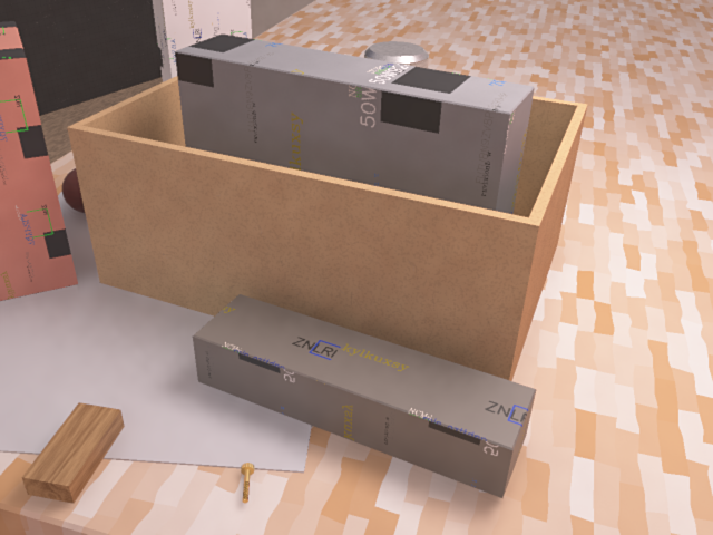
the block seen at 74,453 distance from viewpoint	0.354m
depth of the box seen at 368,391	0.364m
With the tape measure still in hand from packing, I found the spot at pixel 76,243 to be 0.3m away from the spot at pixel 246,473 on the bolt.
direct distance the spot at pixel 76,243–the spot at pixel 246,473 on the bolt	0.3m
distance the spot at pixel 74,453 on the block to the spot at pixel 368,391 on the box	0.162m
